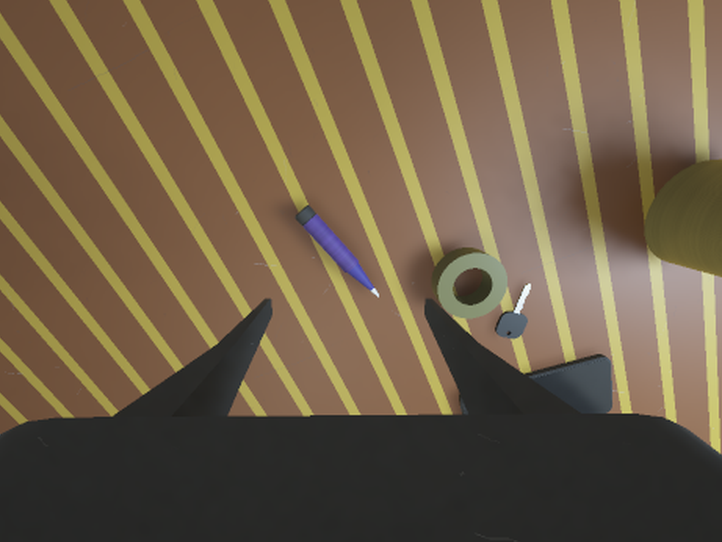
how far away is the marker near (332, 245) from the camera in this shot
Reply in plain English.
Approximately 23.3 centimetres.
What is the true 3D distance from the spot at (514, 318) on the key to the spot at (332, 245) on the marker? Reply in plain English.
17.6 centimetres
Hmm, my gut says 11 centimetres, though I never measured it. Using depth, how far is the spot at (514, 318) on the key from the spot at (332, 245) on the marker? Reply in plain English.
My estimate is 17.6 centimetres.
